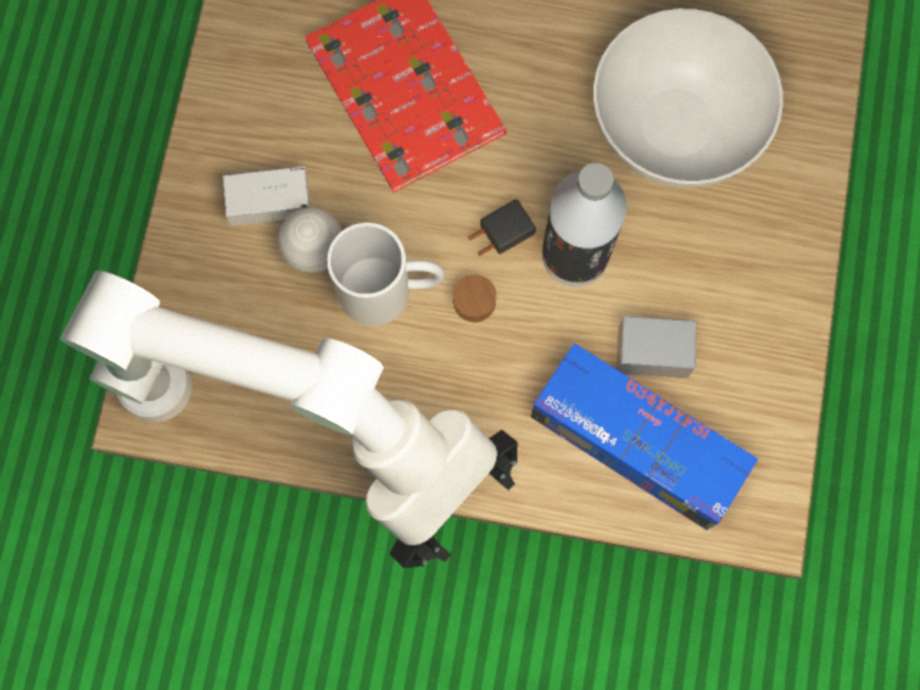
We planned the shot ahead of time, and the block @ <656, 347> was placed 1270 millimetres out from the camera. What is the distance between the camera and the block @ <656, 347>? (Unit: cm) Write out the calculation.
Distance = 127.0 cm (from the question)
So the depth is 127.0 cm.
